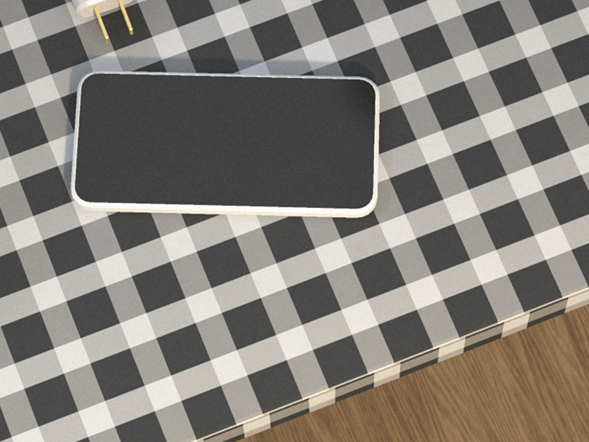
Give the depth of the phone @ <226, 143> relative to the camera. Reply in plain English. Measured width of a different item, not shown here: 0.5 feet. Depth: 4.2 feet.
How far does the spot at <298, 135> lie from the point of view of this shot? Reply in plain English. It's roughly 4.2 feet from the lens.
